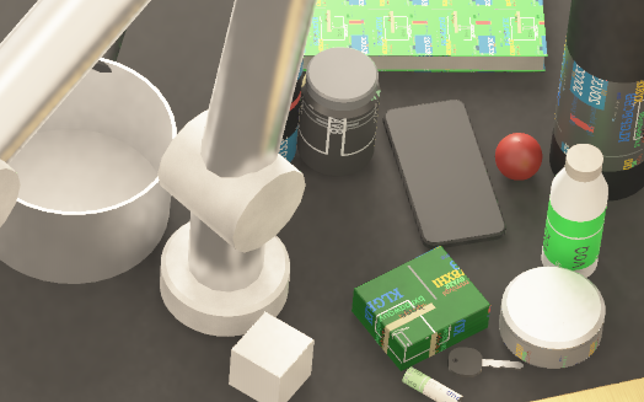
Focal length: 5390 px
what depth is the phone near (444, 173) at 4.52 m from the camera.
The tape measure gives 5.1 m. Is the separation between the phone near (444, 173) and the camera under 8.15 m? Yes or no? yes
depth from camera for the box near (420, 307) That's 4.96 m.
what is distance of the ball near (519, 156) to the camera It's 5.08 m away.
